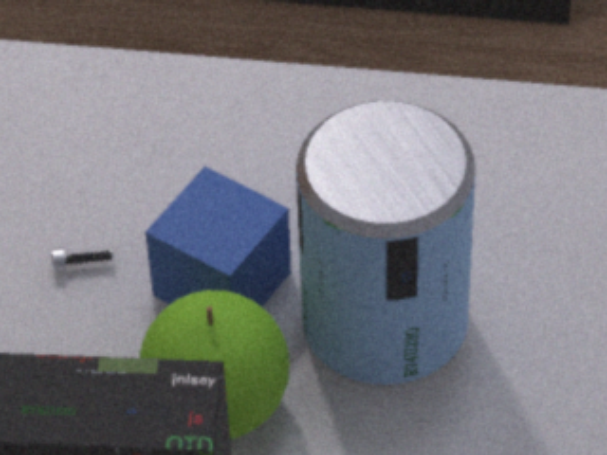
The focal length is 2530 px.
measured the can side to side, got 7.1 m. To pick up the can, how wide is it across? Roughly 7.1 cm. The 7.1 m figure must have the wrong number or unit.
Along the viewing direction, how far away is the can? about 102.3 cm
